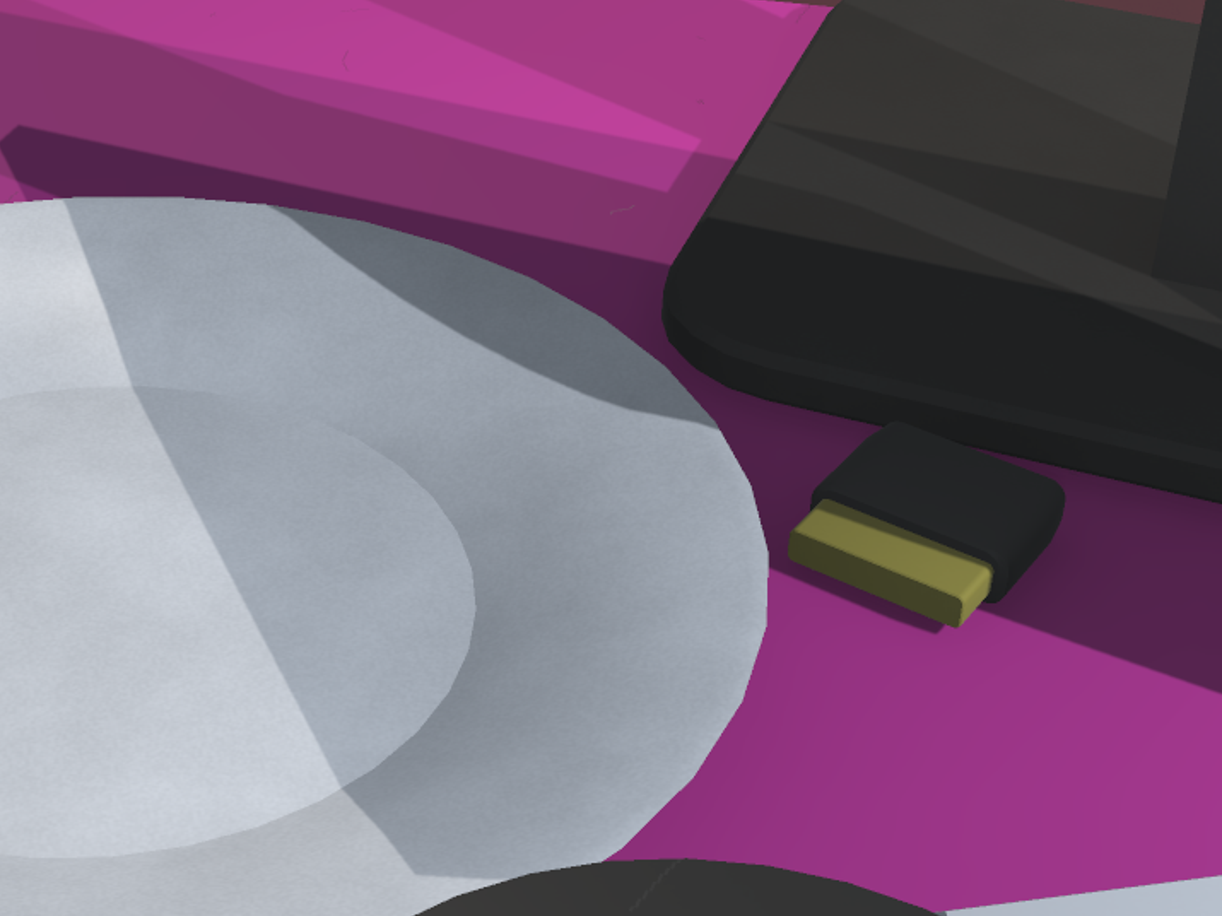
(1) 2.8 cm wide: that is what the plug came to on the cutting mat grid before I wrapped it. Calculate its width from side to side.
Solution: 2.8 cm
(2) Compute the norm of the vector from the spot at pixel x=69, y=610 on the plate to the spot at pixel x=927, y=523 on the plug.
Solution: 10.7 cm
